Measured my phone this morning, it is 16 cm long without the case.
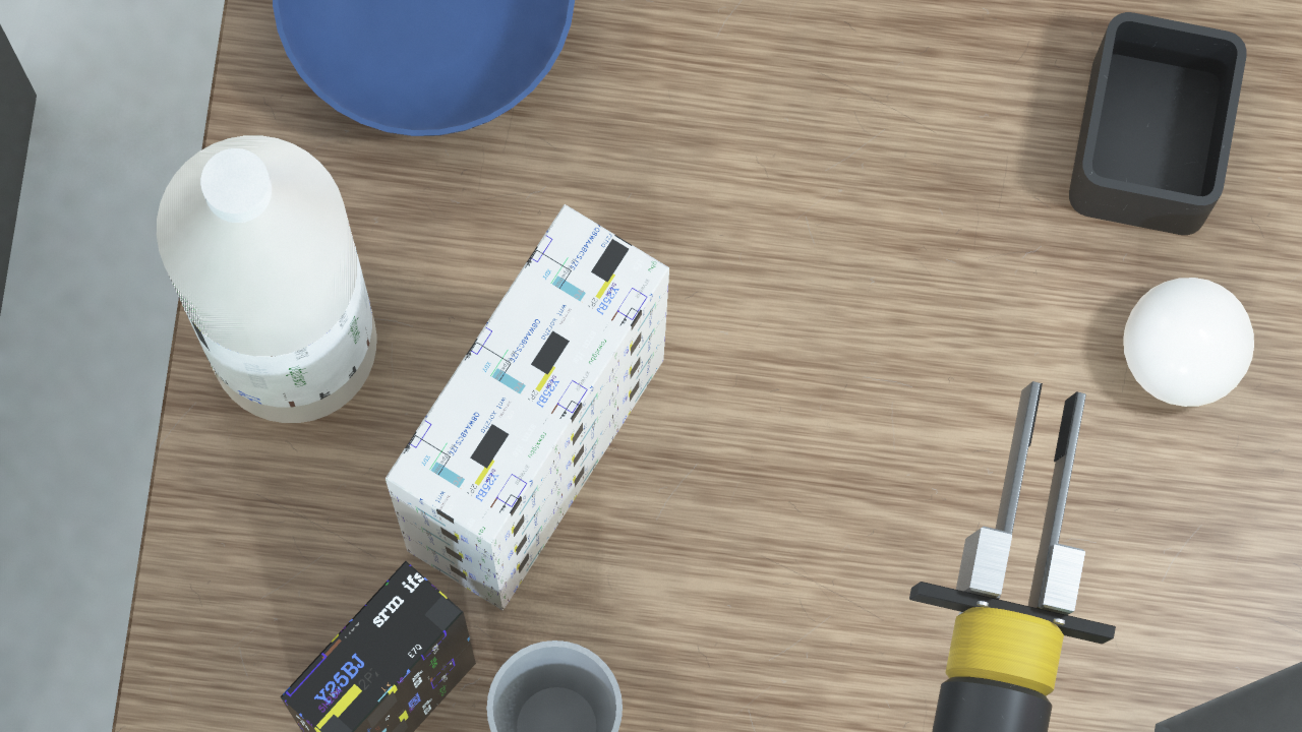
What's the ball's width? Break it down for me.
Distance from the camera ≈ 191.0 cm
Opposite edges: (1143, 387), (1234, 296)
Size in the image = √((1234 − 1143)² + (387 − 296)²) = 129 px
Focal length ≈ 3730 px
Actual size = distance from the camera × size in the image / focal length = 191.0 × 129 / 3730 = 6.6 cm
